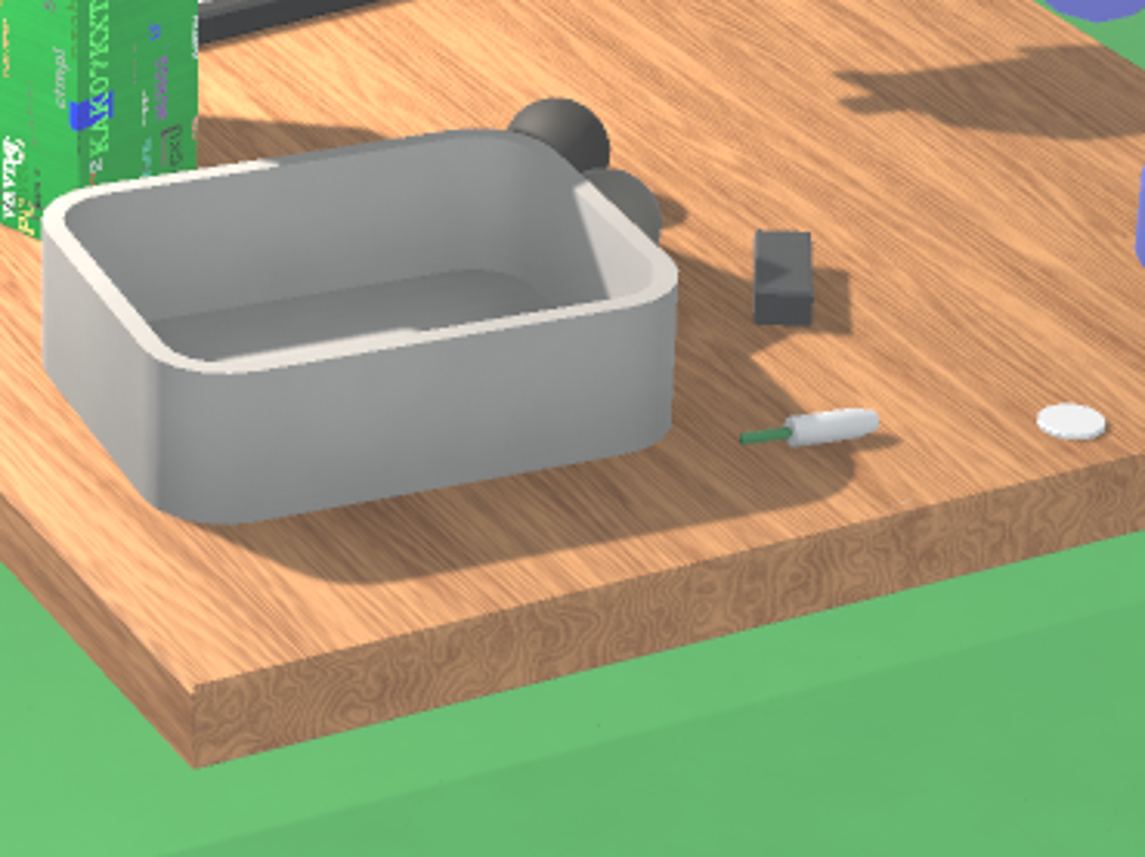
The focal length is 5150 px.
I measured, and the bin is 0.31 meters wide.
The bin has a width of 0.31 meters.
